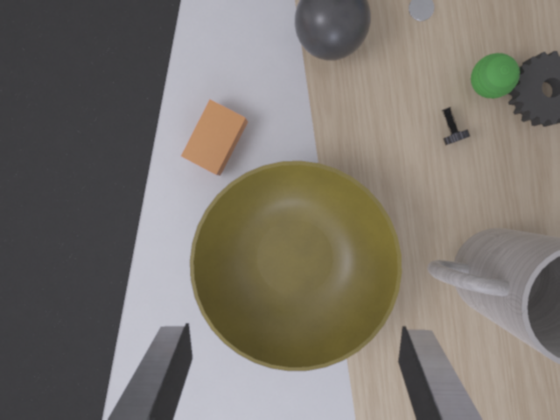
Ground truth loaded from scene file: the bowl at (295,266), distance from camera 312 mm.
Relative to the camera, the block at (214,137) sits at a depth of 298 mm.
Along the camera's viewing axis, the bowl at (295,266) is 312 mm out.
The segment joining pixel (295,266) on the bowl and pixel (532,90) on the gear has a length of 206 mm.
